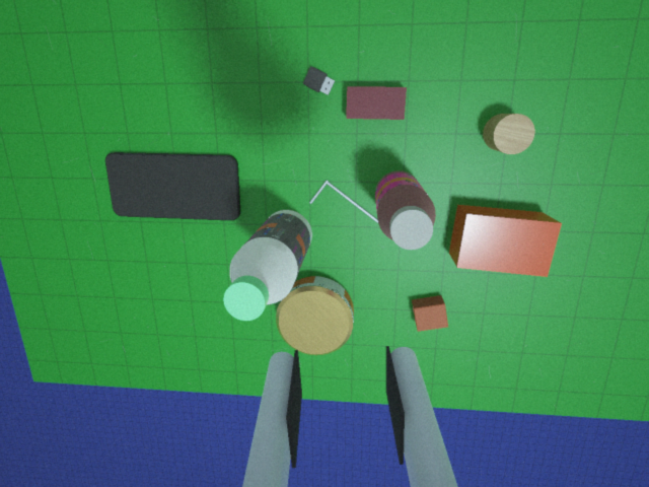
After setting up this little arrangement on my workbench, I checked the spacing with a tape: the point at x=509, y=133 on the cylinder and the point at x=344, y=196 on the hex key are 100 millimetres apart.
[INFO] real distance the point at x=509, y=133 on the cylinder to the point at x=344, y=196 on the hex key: 100 millimetres
